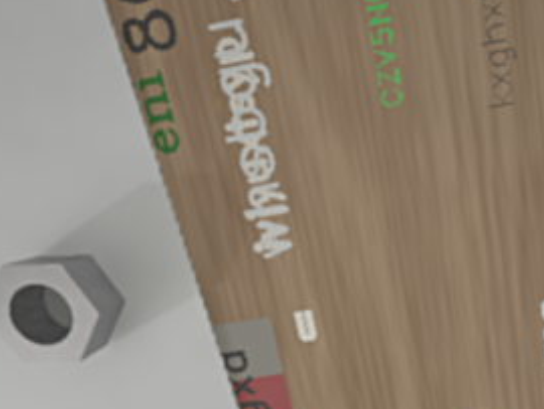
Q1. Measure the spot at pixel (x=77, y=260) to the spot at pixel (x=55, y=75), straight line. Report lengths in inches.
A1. 2.7

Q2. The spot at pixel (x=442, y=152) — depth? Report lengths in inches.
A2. 7.9

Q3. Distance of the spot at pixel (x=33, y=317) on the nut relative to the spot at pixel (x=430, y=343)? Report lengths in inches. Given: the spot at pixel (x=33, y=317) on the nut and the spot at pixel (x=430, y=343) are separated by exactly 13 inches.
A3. 13

